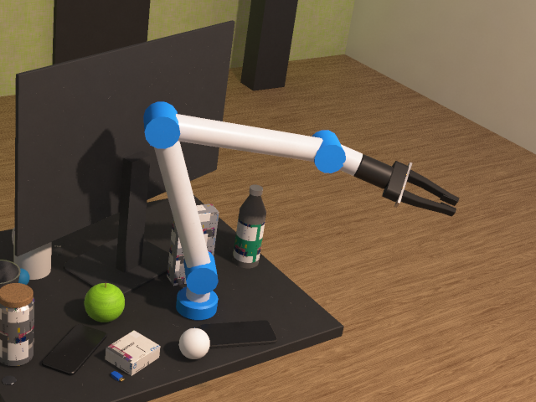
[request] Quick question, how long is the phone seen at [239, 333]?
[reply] 14 cm end to end.
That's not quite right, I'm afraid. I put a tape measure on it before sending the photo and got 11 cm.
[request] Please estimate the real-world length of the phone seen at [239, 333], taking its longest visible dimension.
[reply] The answer is 11 cm.
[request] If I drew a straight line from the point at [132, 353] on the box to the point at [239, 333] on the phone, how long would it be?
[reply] I get 19 cm.
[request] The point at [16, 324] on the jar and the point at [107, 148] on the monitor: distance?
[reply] It comes to 32 cm.
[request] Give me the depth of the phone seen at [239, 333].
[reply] 147 cm from the camera.
